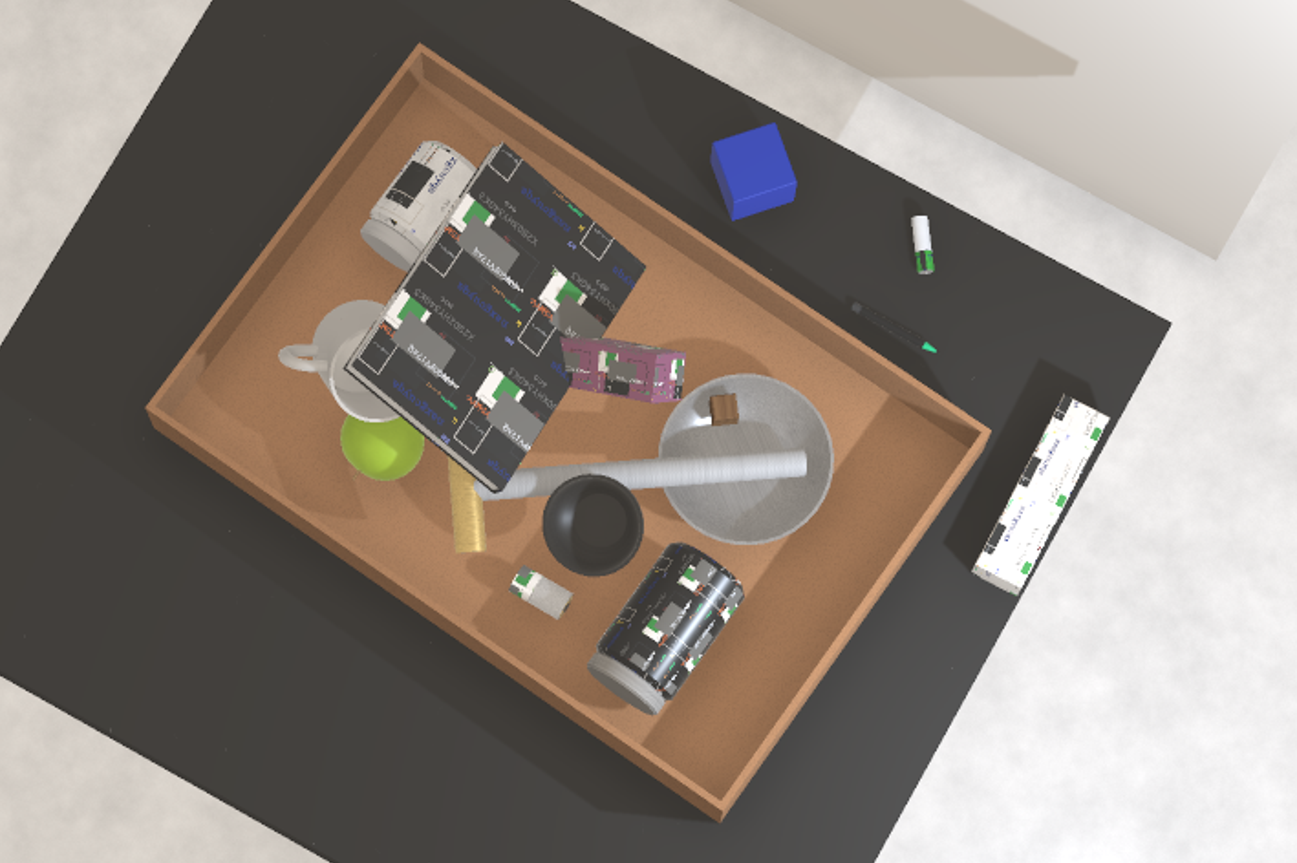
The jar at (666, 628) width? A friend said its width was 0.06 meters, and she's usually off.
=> 0.08 meters
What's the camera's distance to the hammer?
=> 3.39 meters
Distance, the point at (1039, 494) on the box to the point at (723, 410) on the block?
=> 0.28 meters
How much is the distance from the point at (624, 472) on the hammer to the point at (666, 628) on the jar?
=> 0.14 meters
